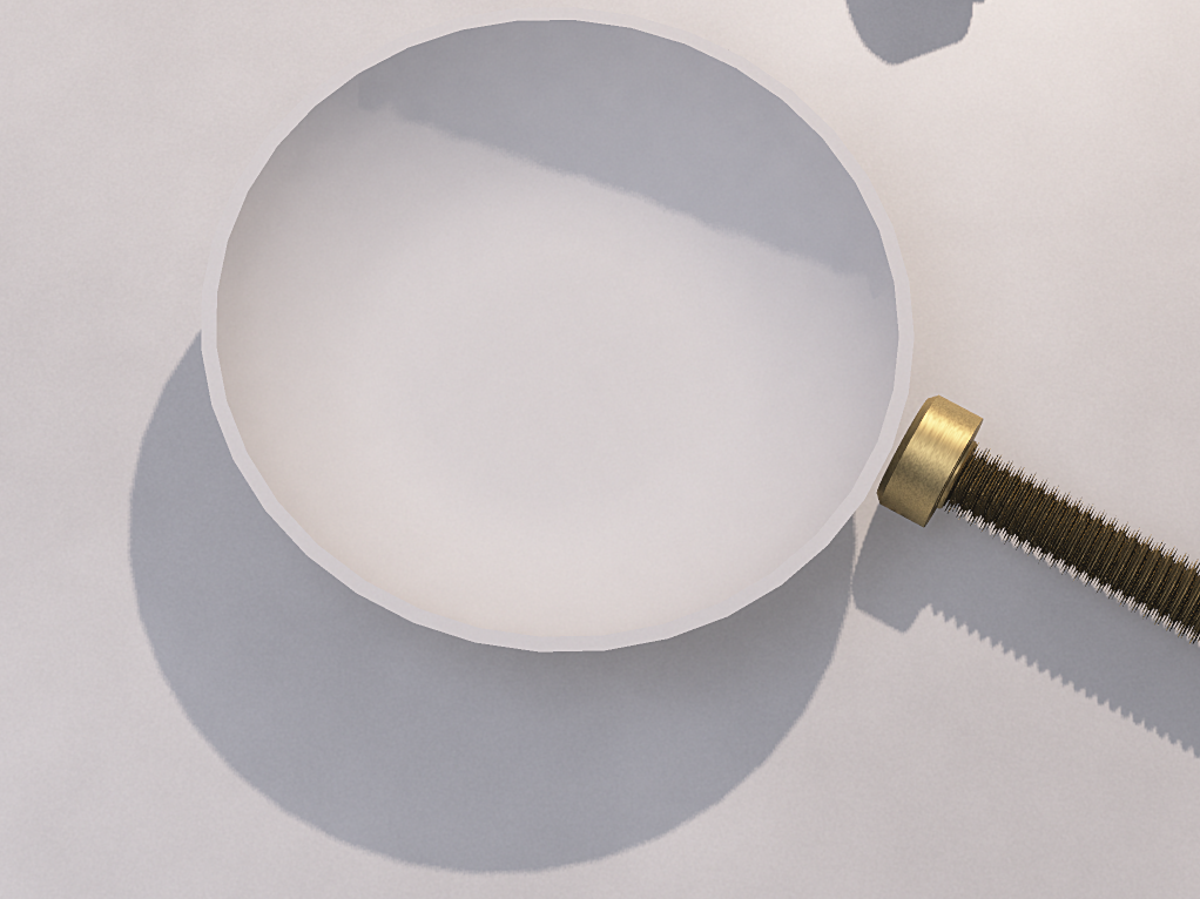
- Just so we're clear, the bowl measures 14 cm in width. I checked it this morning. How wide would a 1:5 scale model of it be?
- It works out to 2.8 cm.
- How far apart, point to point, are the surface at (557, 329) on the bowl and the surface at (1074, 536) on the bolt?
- I get 11.4 cm.
